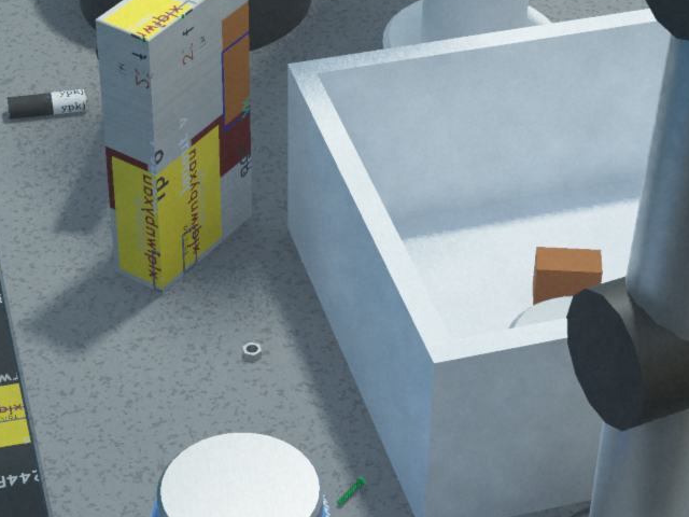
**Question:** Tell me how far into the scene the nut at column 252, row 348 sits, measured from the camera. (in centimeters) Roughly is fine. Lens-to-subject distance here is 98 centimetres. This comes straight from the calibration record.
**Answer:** 98 centimetres.

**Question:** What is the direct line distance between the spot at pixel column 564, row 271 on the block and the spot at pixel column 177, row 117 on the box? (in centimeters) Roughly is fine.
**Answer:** I get 21 centimetres.

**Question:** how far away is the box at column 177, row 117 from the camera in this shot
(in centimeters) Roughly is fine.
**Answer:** It's 96 centimetres away.

